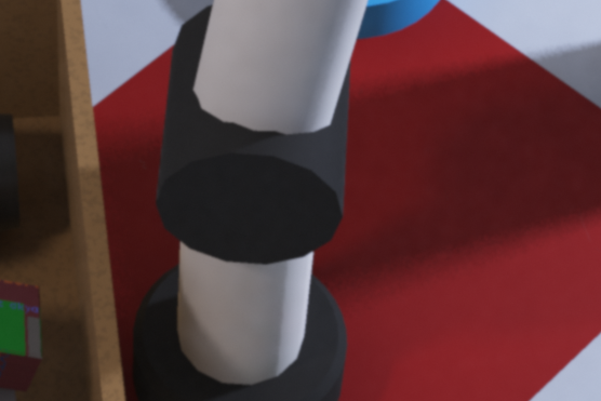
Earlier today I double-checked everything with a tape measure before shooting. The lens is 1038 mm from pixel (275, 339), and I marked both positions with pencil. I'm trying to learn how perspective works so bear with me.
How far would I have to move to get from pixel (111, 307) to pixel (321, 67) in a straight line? 144 mm
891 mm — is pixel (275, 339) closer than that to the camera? No
